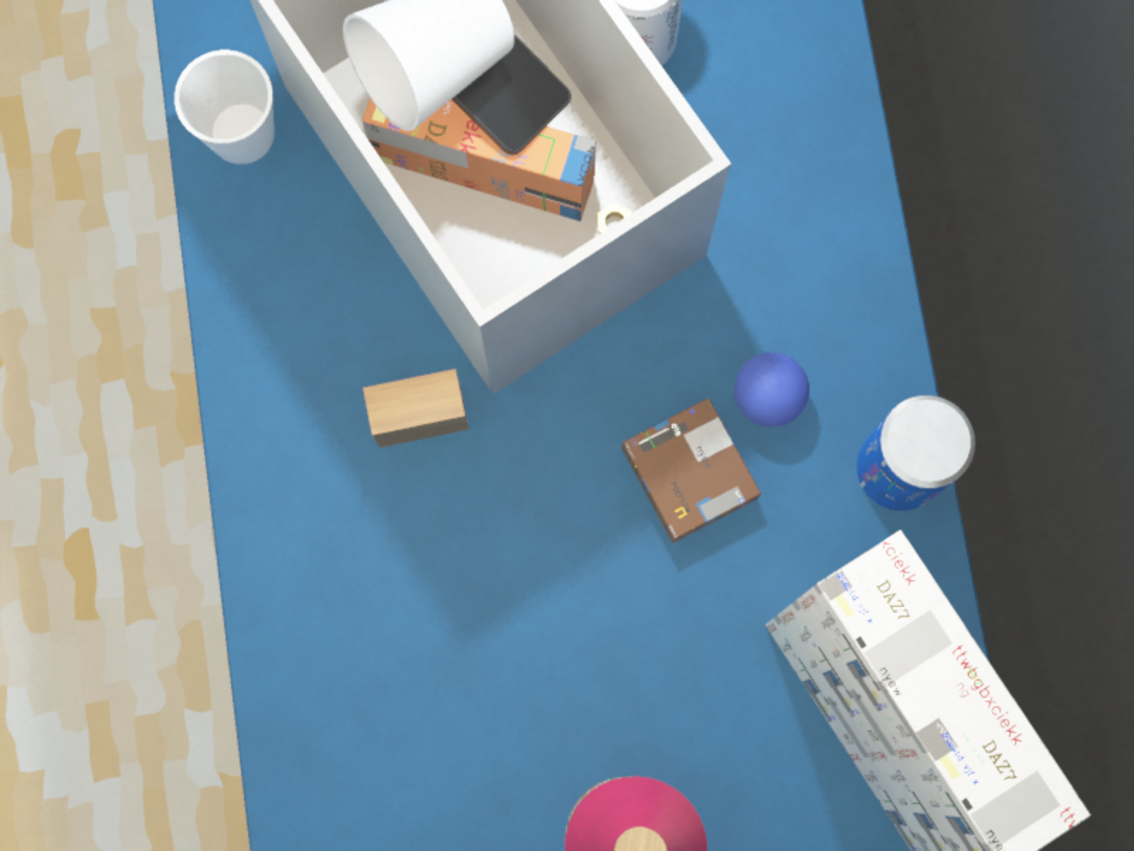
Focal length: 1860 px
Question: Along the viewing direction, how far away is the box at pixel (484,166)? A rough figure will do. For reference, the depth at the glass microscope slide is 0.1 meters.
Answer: 1.4 meters

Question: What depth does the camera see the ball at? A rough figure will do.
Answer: 1.4 meters

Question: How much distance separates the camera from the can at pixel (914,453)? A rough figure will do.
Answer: 1.3 meters

